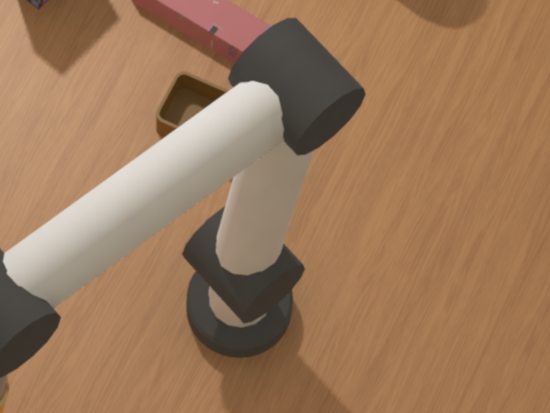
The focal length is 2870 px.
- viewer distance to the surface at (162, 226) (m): 2.7
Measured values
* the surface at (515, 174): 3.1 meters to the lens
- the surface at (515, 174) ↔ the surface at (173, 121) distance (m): 0.4
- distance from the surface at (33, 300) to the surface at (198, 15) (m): 0.7
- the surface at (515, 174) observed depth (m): 3.1
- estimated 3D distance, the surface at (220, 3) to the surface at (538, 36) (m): 0.4
